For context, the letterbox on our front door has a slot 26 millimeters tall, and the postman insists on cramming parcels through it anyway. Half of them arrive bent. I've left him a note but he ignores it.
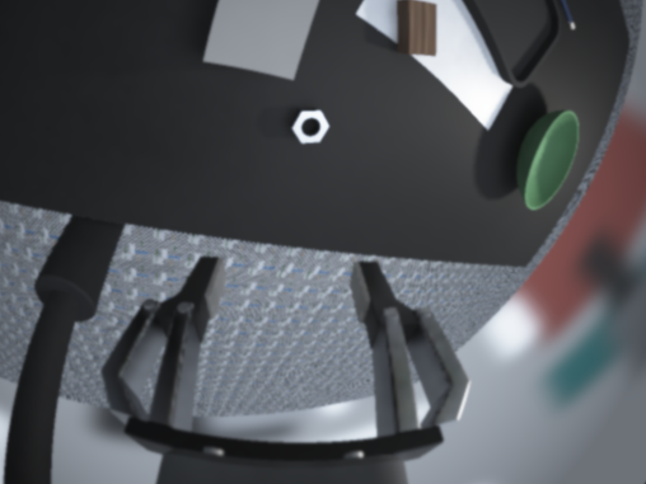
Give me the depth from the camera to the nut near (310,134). 212 millimeters
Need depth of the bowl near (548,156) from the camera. 341 millimeters
